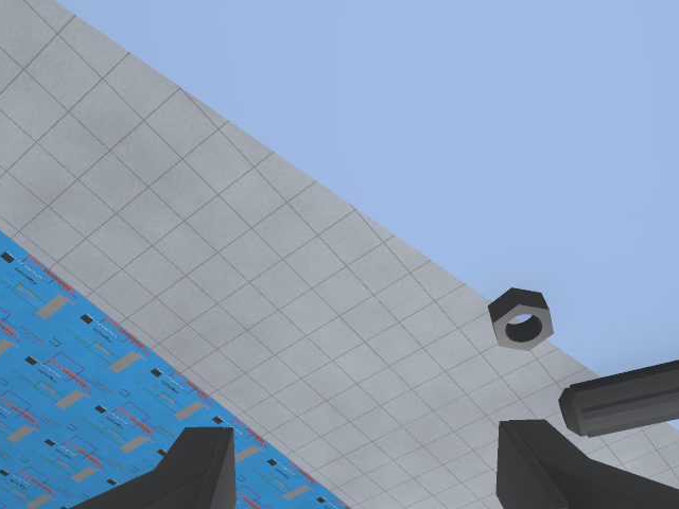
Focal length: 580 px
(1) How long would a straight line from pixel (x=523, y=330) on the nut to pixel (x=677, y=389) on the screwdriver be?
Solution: 49 millimeters
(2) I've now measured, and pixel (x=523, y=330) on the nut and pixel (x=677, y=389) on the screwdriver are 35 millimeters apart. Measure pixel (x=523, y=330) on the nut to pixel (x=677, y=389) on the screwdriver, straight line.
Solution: 35 millimeters
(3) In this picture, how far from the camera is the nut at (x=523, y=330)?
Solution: 126 millimeters
